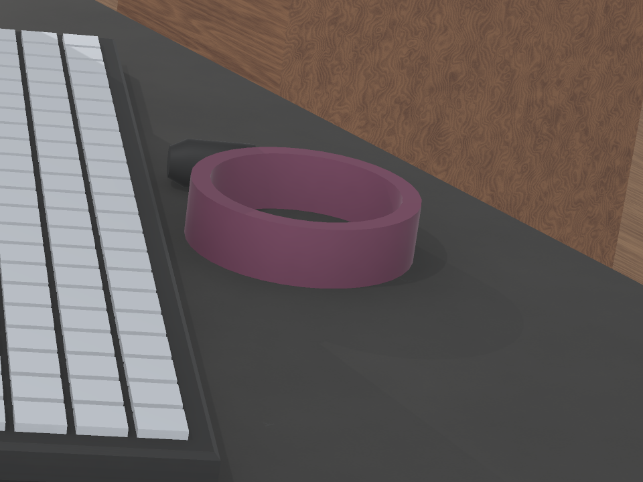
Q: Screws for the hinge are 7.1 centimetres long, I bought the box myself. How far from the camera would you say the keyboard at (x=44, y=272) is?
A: 90.7 centimetres
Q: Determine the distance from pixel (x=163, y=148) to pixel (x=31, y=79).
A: 6.6 centimetres
